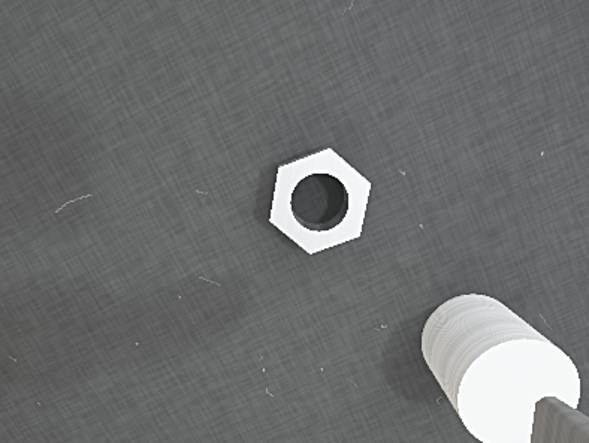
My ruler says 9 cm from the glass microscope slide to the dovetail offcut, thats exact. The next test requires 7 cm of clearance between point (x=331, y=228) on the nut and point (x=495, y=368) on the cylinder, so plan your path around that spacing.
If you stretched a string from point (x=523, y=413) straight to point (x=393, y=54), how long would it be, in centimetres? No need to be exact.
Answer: 15
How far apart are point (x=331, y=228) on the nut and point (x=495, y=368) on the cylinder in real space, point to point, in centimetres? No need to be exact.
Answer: 8
